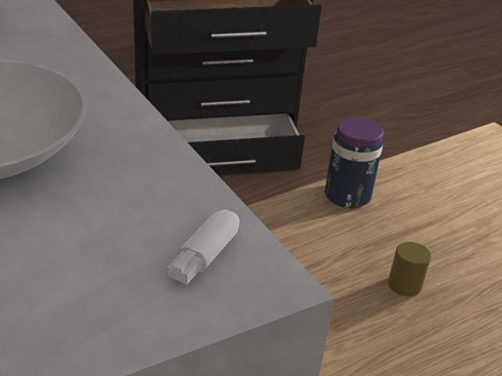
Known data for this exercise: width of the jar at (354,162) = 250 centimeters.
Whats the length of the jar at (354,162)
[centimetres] It measures roughly 14.3 centimeters.
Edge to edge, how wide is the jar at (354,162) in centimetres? About 7.3 centimeters, going by the photo. Is 250 centimeters a typo?
